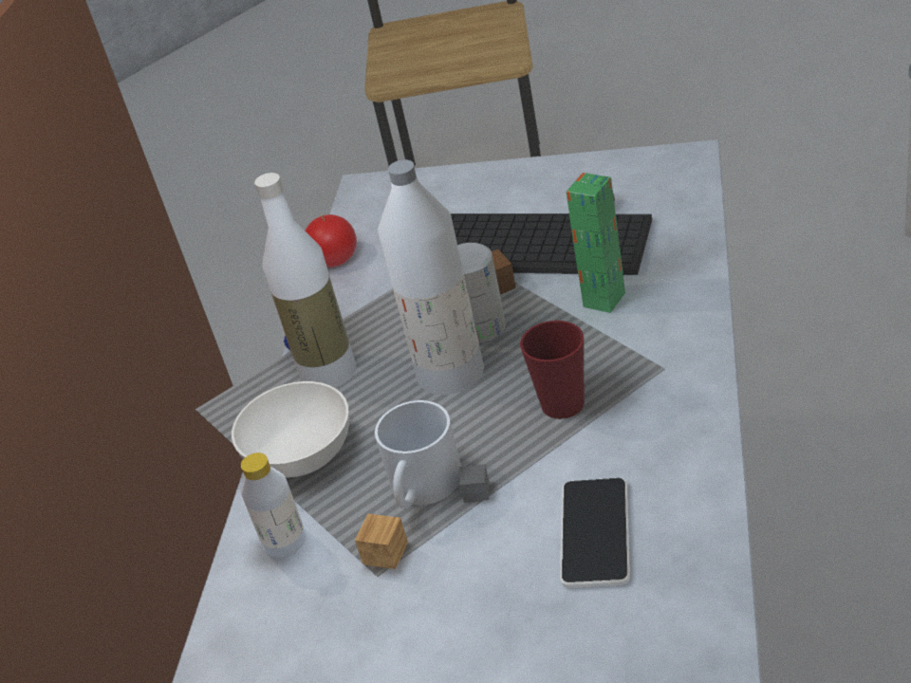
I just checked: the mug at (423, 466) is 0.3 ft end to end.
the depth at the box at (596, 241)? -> 4.1 ft
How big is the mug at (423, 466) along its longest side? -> 0.3 ft
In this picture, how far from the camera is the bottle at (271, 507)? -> 3.5 ft
